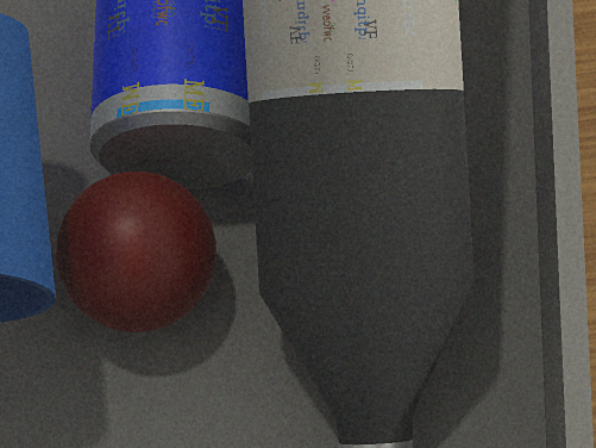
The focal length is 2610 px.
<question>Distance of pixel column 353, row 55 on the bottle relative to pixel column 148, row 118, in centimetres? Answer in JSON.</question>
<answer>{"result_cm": 9.7}</answer>
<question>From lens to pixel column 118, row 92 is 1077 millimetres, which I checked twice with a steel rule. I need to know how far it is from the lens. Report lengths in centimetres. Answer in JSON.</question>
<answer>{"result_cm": 107.7}</answer>
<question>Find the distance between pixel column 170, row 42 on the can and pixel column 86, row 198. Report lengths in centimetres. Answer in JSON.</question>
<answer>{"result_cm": 7.4}</answer>
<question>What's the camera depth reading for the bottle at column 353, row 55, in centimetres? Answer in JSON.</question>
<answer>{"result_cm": 102.2}</answer>
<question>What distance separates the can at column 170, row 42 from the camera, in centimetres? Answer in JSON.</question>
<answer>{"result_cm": 107.7}</answer>
